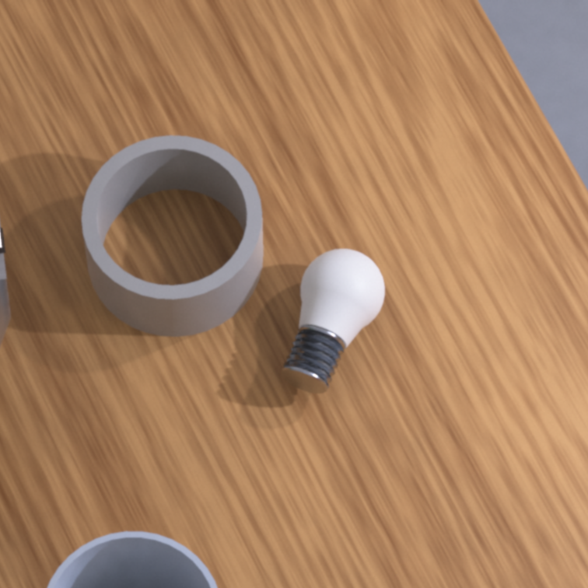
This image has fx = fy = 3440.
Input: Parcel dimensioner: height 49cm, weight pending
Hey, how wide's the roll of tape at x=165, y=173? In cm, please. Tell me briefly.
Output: That'd be about 9 cm.
